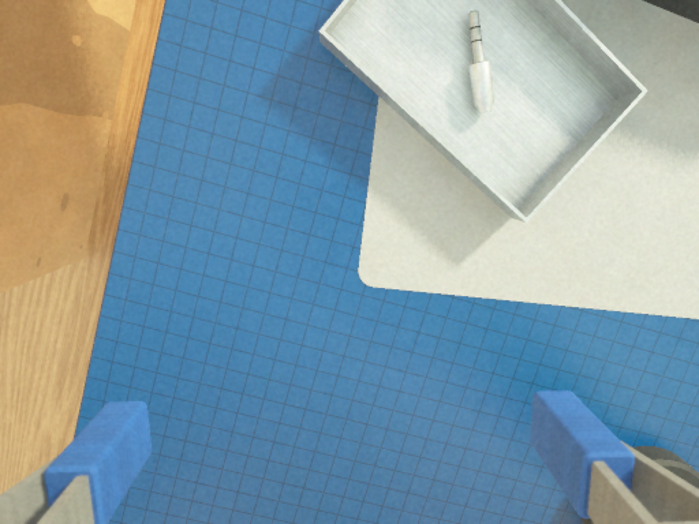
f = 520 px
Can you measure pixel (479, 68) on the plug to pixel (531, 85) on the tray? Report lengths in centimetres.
Approximately 4 centimetres.
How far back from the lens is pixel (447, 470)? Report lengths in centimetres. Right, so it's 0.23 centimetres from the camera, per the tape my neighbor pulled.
That 0.23 centimetres doesn't fit this picture. I'd estimate 37.7 centimetres.
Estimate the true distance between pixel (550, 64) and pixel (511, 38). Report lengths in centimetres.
Approximately 3 centimetres.
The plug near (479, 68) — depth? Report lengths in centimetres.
Approximately 30.7 centimetres.
